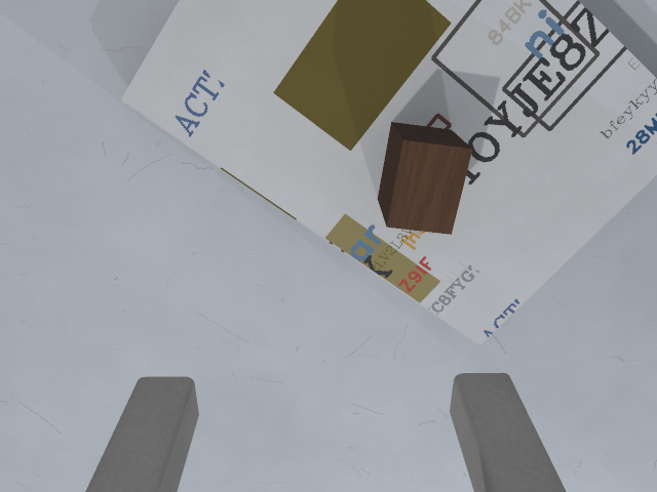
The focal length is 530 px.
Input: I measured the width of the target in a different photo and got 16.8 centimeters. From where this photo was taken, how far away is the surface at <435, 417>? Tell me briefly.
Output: It's roughly 28 centimeters from the lens.
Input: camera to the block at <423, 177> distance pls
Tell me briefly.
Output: I'd estimate 17.9 centimeters.
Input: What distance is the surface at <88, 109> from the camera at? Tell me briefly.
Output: 20.9 centimeters from the camera.
